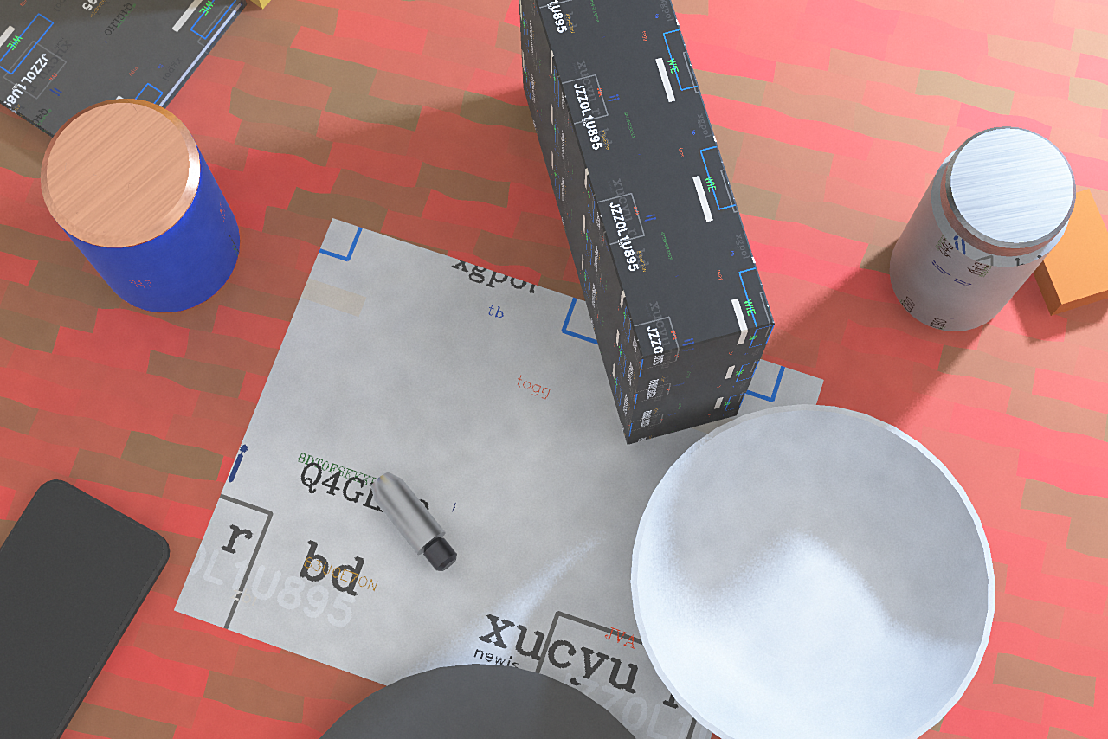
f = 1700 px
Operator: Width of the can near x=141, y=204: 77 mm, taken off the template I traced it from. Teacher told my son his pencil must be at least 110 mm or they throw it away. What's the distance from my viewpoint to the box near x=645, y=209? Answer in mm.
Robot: 773 mm.
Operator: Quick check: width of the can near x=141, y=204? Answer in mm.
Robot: 77 mm wide.
